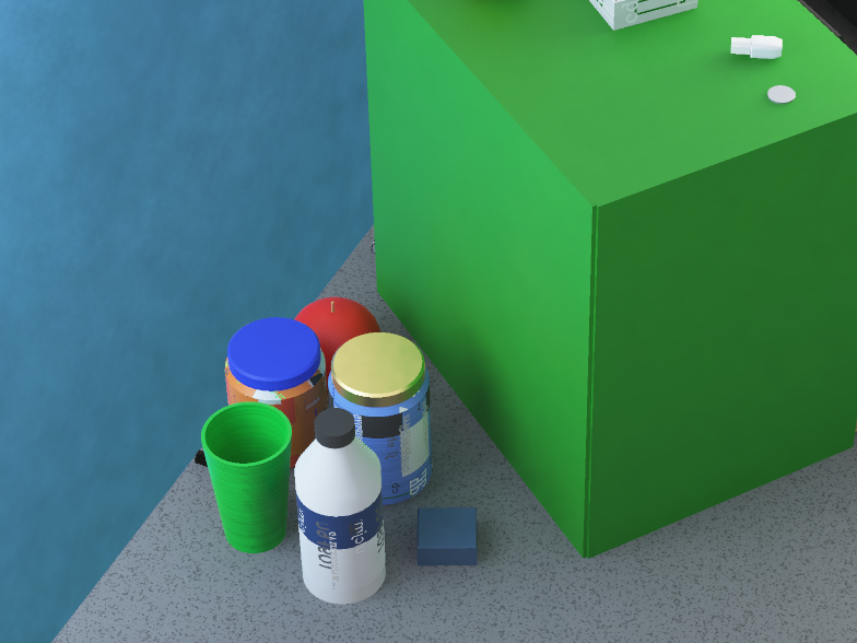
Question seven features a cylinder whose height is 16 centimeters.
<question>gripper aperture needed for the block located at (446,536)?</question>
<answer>approx. 5 centimeters</answer>
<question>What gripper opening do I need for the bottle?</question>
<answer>approx. 6 centimeters</answer>
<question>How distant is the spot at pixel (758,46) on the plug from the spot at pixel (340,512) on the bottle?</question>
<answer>approx. 47 centimeters</answer>
